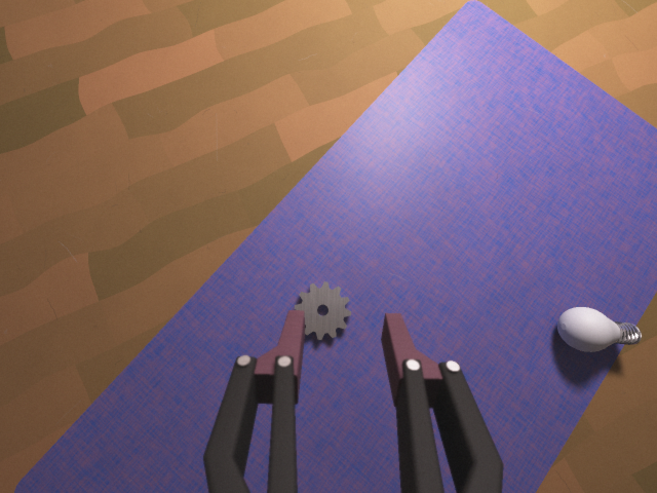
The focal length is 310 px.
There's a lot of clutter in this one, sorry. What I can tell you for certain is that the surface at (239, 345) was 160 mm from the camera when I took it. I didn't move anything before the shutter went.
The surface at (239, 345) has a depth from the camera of 160 mm.
